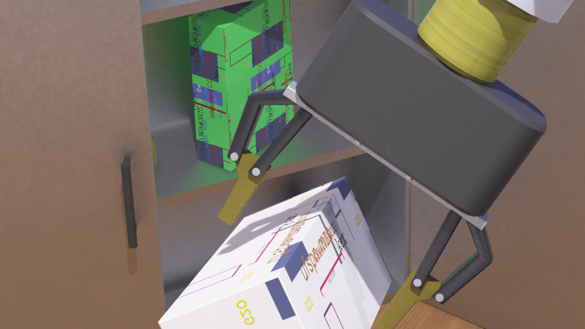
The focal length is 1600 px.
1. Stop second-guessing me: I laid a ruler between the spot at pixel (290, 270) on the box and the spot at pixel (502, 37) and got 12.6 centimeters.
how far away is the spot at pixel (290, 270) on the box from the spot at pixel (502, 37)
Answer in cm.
12.6 centimetres
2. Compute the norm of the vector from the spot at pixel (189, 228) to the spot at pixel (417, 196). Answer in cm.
26.7 centimetres
